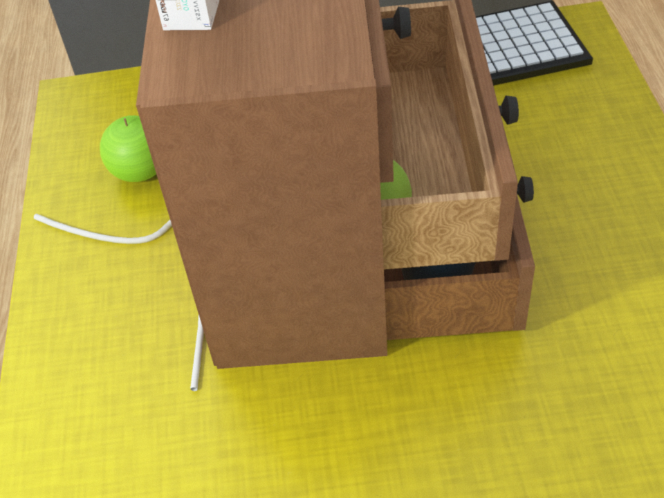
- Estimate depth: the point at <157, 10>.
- Around 73.7 centimetres
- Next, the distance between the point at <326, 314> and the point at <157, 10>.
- Around 31.1 centimetres
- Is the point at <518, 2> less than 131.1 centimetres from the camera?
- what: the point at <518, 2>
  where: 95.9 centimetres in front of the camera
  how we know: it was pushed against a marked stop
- Yep
